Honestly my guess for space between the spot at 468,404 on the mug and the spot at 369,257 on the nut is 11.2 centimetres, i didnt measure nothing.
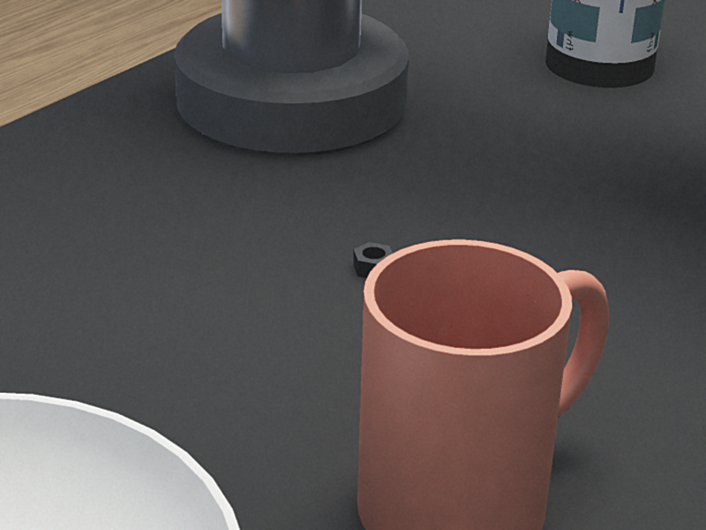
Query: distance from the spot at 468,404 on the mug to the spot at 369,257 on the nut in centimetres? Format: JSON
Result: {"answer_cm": 20.2}
